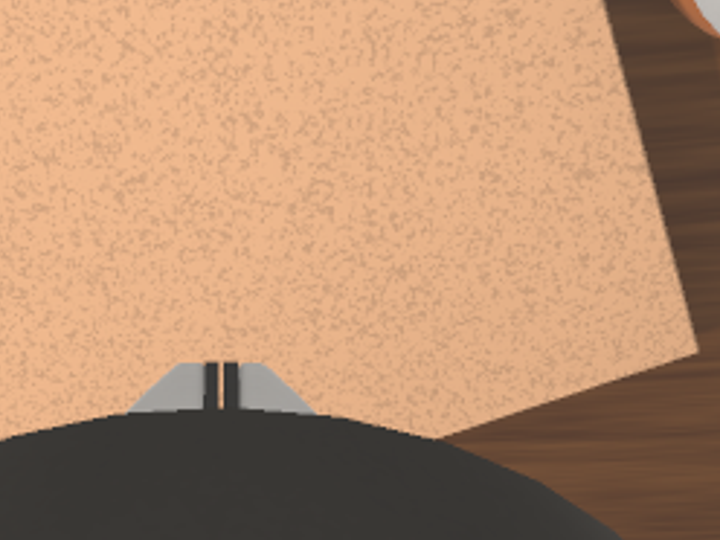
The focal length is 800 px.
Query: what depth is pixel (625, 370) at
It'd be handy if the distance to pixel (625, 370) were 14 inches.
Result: ~9 inches.
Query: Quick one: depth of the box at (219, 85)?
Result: ~7 inches.
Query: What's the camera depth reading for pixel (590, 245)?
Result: ~8 inches.
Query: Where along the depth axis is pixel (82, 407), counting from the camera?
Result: ~8 inches.
